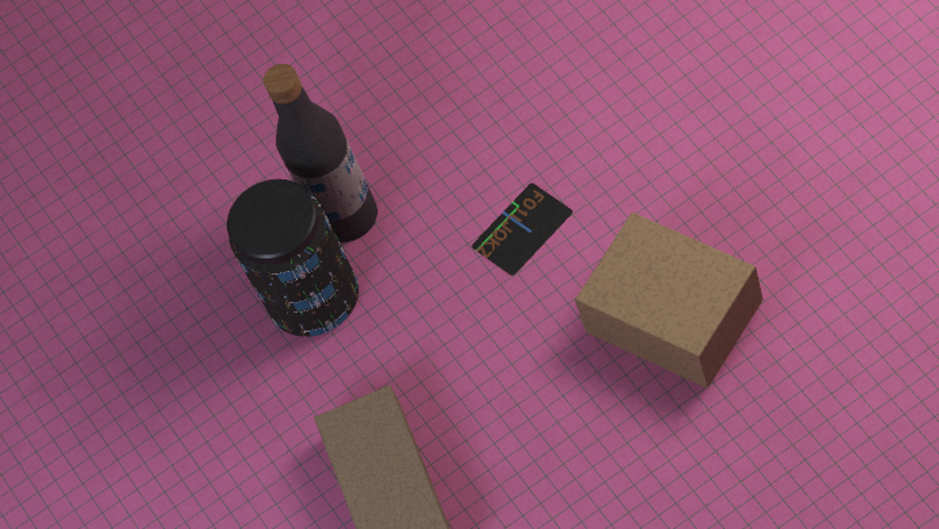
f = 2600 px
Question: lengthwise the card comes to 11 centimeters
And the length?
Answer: The longest visible dimension of the card is 11 centimeters.

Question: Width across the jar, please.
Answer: The width across the jar works out to 11 centimeters.

